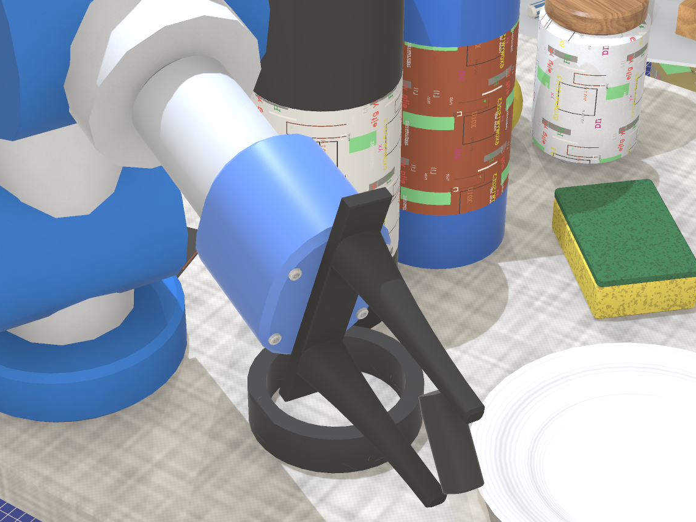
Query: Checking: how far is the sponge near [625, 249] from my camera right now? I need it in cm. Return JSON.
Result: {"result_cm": 107.4}
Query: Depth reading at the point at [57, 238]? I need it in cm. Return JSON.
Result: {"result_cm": 93.9}
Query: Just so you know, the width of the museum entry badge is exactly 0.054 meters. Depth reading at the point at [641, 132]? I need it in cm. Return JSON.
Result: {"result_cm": 123.2}
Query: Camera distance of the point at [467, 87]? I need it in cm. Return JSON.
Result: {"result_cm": 103.3}
